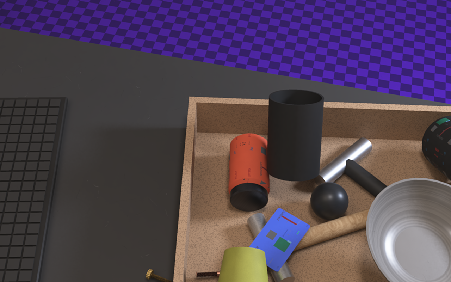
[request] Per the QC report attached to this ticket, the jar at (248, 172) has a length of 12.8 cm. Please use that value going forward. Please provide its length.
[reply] 12.8 cm
